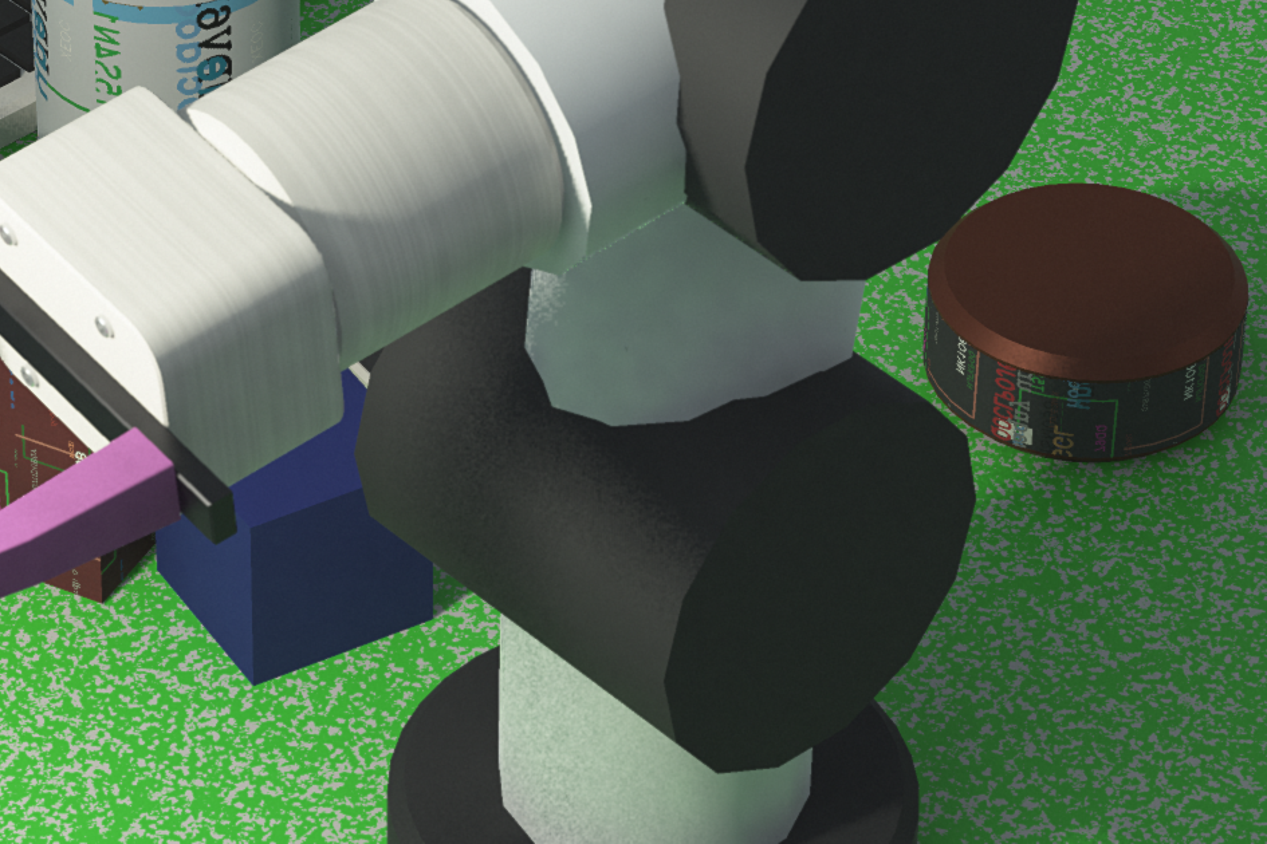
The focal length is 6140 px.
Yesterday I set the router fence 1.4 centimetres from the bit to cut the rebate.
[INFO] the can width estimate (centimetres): 8
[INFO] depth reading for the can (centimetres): 161
